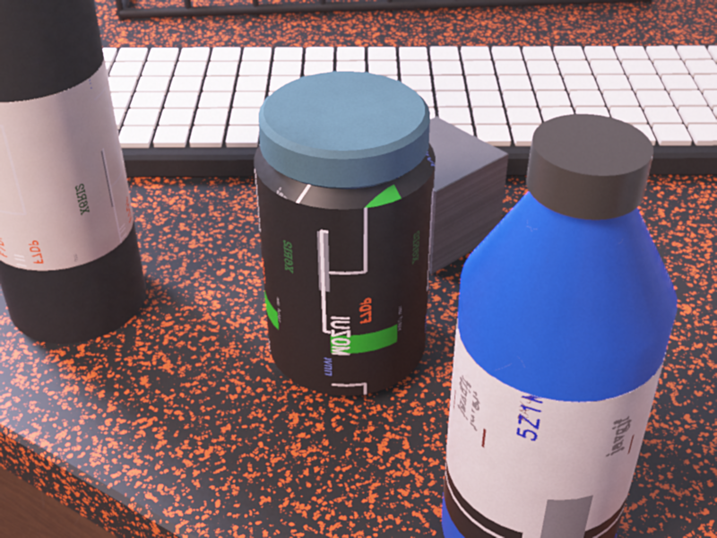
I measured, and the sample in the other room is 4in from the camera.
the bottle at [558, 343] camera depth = 10in
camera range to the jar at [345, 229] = 13in
